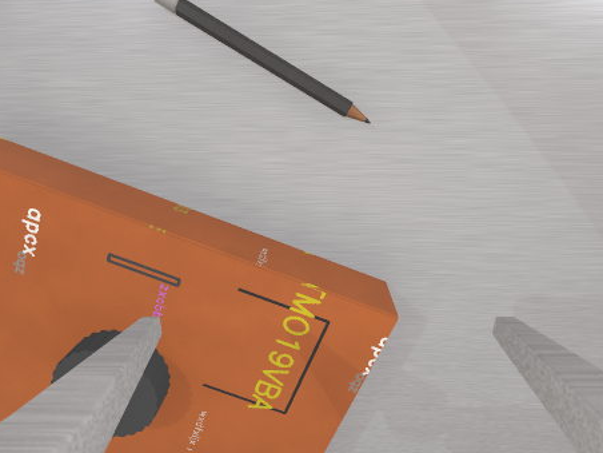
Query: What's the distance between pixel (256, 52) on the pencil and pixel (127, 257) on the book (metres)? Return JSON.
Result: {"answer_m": 0.112}
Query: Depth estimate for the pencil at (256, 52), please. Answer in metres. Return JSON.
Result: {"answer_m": 0.16}
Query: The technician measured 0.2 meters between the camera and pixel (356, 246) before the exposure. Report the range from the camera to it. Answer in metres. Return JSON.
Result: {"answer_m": 0.2}
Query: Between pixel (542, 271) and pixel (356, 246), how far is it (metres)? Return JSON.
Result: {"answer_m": 0.103}
